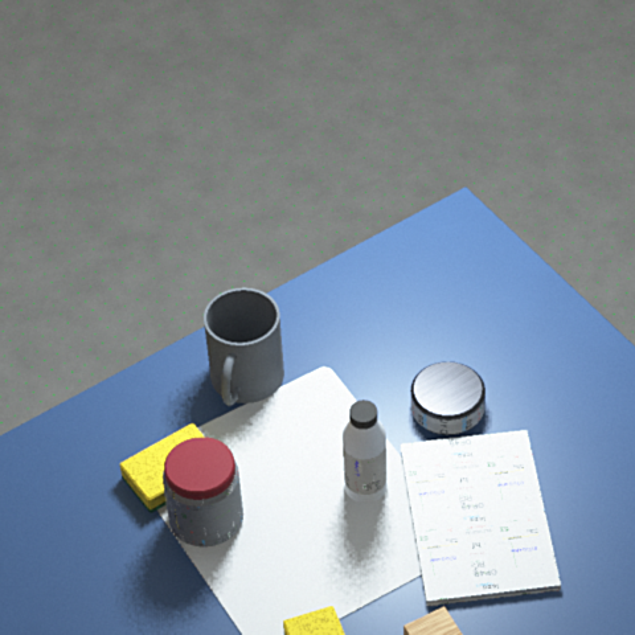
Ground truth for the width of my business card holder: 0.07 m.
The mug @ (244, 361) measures 0.08 m across.
